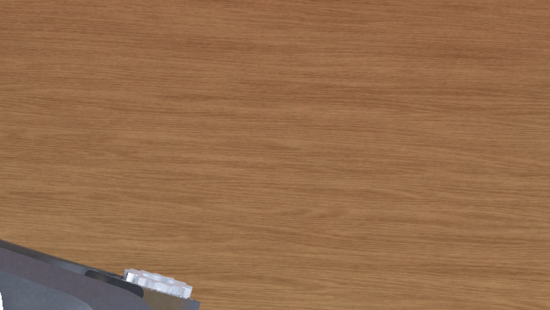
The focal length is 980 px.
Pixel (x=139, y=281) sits 362 millimeters from the camera.
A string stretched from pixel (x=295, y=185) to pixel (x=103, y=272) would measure 1303 millimeters.
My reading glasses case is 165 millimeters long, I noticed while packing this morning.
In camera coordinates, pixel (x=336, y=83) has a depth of 1832 millimeters.
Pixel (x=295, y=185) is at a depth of 1661 millimeters.
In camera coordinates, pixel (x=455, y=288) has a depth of 1535 millimeters.
